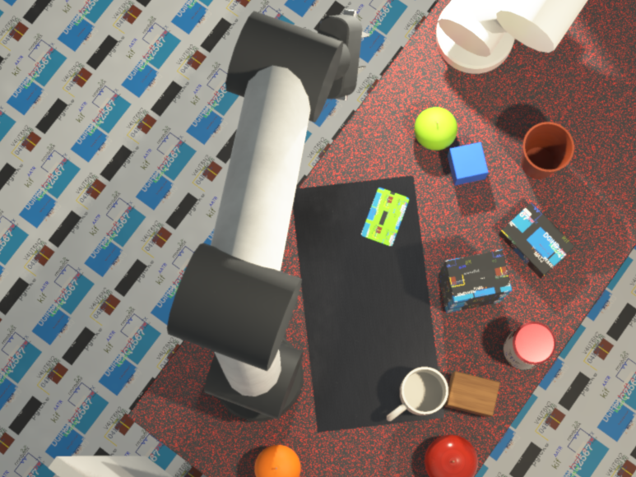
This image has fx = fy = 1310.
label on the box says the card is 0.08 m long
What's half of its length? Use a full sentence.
That would be 0.04 m.
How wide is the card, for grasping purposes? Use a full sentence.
The true width of the card is 0.05 m.
